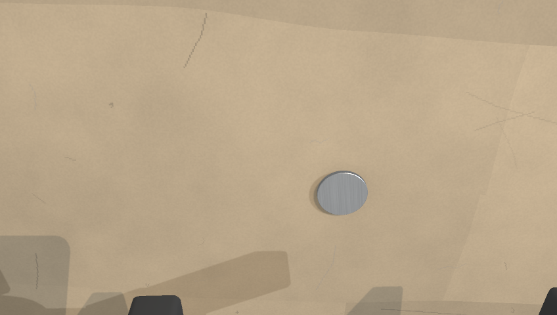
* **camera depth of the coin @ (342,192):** 17.4 centimeters
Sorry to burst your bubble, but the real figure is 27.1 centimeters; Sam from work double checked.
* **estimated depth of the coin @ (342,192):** 27.1 centimeters
